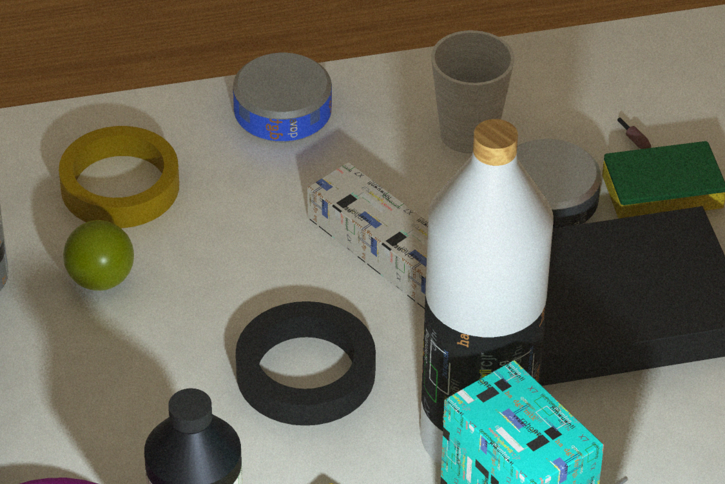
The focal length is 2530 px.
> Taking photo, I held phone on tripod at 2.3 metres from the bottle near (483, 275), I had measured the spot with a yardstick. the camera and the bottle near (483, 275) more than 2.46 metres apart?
no
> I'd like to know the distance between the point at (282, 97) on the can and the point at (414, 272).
0.31 metres
